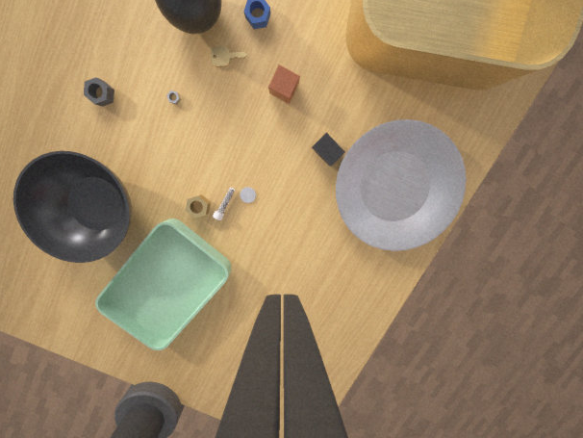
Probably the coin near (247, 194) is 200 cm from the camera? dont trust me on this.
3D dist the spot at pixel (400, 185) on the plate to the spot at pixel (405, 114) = 8.8 cm
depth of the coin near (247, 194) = 33.8 cm
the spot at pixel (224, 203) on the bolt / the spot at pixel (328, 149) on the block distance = 14.5 cm
